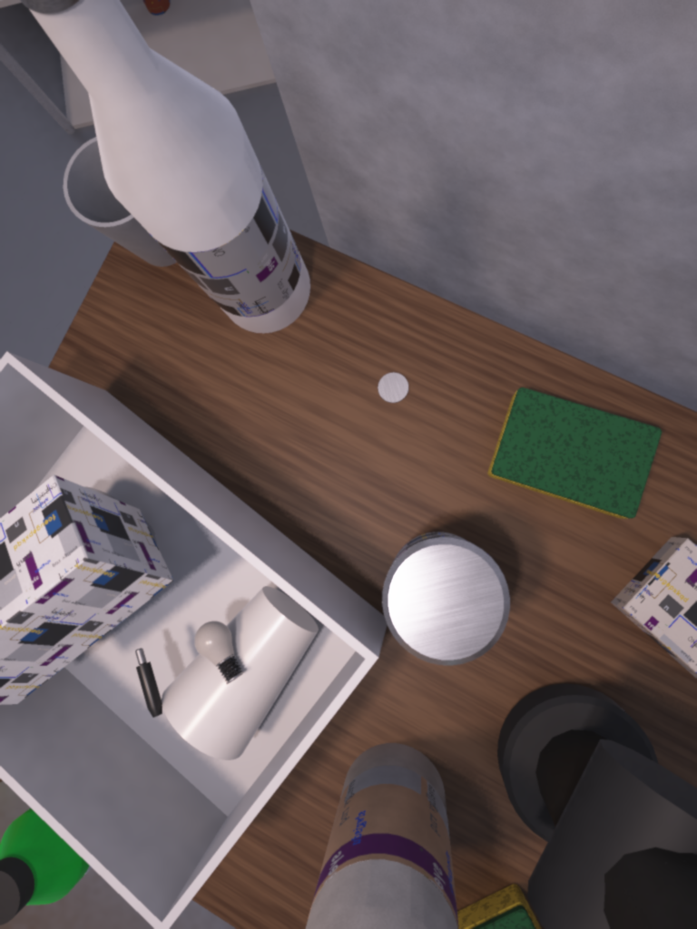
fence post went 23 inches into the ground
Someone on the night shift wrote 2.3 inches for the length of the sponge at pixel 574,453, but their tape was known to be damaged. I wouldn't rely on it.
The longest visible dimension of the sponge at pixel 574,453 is 4.2 inches.
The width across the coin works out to 0.9 inches.
